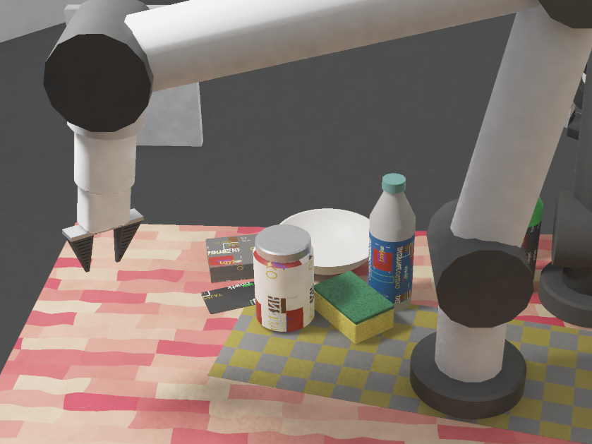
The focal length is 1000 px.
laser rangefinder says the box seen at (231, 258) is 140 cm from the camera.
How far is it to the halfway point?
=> 70 cm.
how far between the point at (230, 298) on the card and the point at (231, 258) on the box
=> 6.5 cm.
